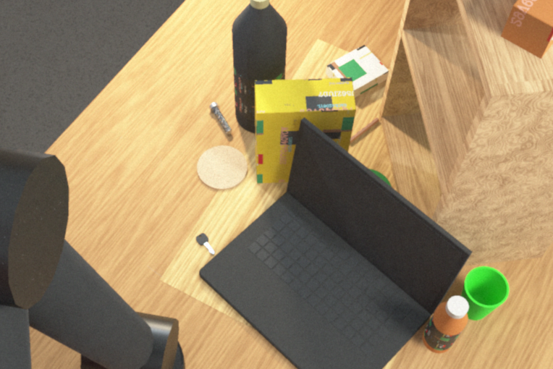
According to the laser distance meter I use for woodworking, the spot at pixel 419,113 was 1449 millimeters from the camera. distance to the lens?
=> 1449 millimeters
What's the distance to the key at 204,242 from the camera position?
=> roughly 1325 millimeters
